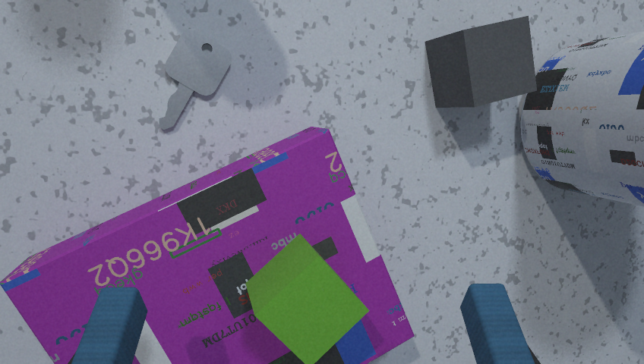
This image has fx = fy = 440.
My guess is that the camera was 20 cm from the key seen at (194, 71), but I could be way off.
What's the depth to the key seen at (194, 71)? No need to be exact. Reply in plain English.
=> The distance between the lens and the key seen at (194, 71) is 17 cm.
